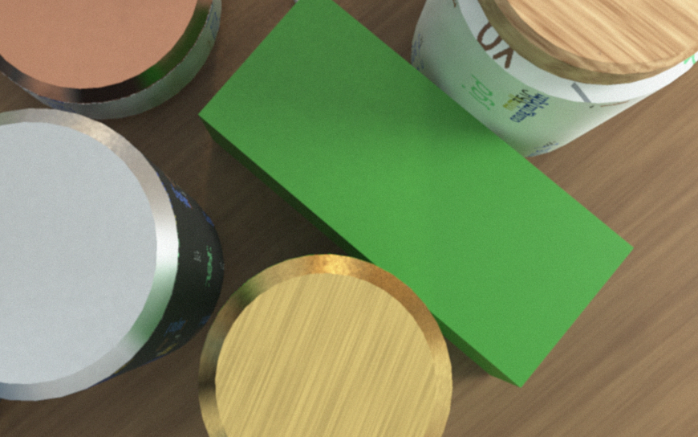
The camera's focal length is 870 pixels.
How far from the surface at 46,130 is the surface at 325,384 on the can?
8.4 cm
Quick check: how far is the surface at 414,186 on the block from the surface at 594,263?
6 cm
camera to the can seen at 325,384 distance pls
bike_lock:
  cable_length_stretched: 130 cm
17.9 cm
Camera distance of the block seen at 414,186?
27.4 cm
